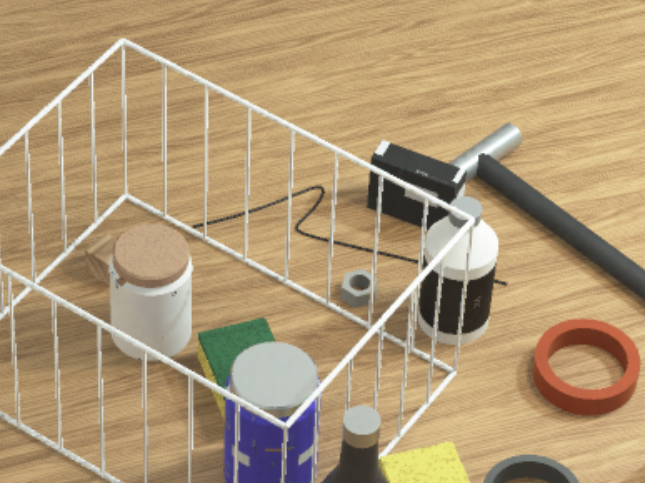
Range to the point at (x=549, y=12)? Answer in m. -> 2.92 metres
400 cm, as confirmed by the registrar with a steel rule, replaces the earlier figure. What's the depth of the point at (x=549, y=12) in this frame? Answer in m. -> 4 metres
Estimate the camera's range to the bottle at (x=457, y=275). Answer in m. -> 3.46 metres
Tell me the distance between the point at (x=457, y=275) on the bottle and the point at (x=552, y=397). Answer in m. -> 0.2 metres
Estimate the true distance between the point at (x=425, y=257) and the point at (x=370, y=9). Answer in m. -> 0.62 metres
